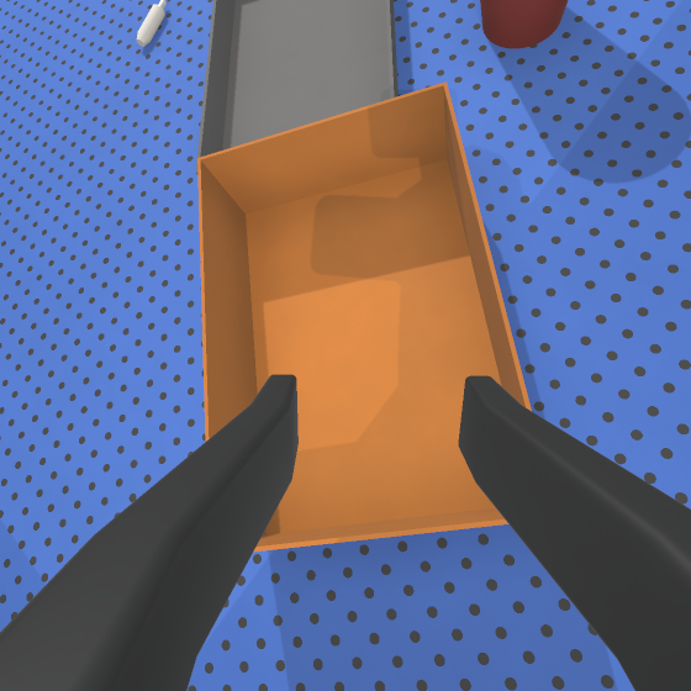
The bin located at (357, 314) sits 11.2 in from the camera.
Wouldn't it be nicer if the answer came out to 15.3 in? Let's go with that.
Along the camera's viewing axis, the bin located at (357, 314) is 11.2 in out.
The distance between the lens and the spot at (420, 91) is 9.7 in.
